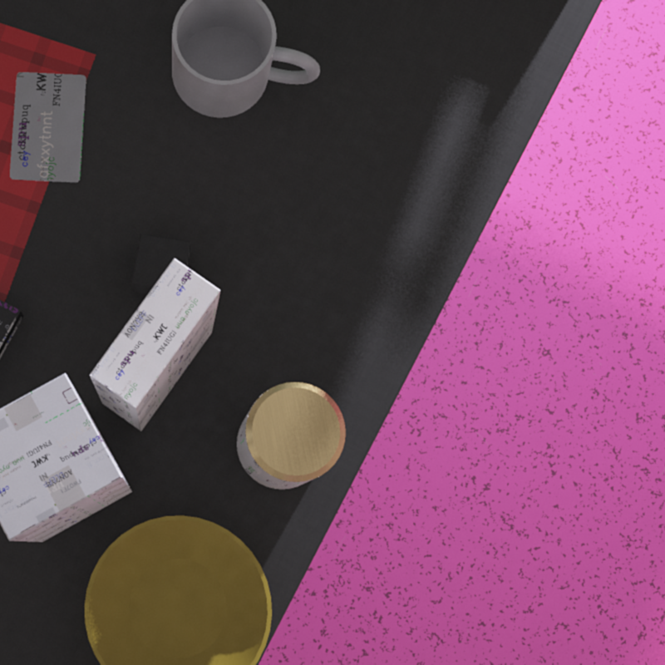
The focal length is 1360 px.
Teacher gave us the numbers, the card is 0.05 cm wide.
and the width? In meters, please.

That 0.05 cm doesn't fit this picture. I'd estimate 0.05 m.

